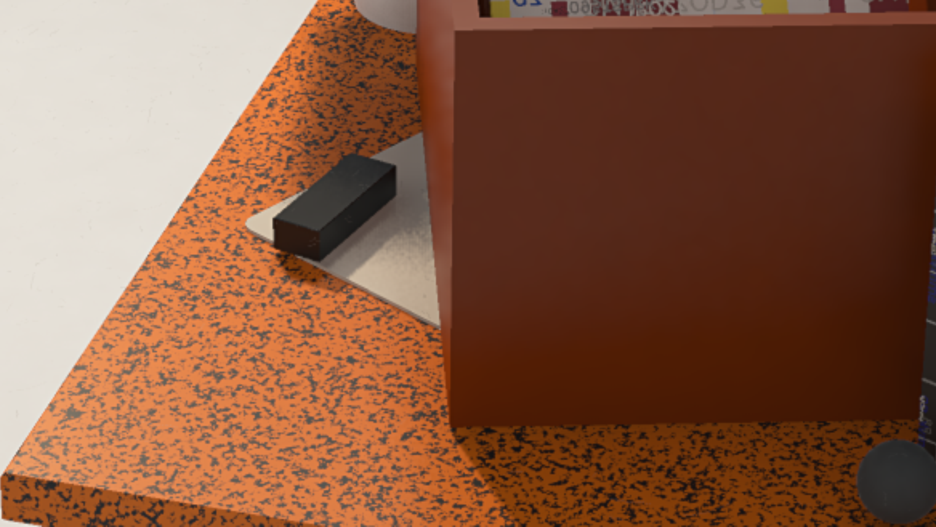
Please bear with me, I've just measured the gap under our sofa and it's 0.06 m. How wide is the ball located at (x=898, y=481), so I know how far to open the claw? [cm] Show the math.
Depth ≈ 193.1 cm
Endpoints: (868, 451), (928, 511)
Size in pixels = √((928 - 868)² + (511 - 451)²) = 85 px
Focal length ≈ 4110 px
Real size = depth · size in pixels / focal length = 193.1 · 85 / 4110 = 4.0 cm
